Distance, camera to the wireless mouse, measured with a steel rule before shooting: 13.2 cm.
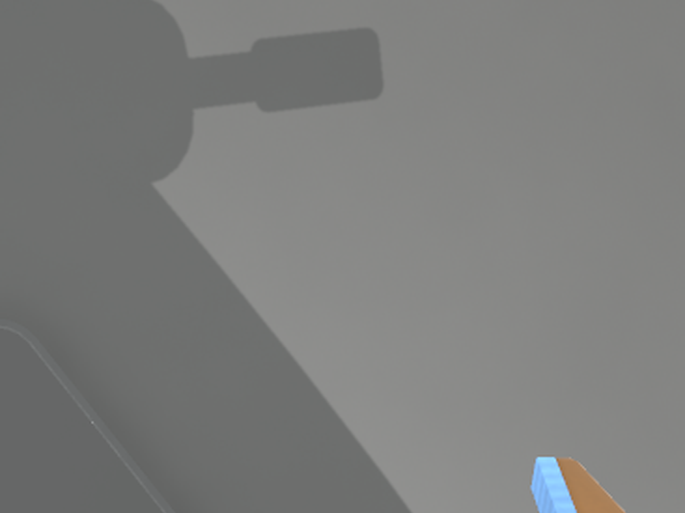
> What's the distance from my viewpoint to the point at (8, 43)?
22.1 cm.
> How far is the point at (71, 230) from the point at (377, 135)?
7.4 cm.
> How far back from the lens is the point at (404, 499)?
24 cm.
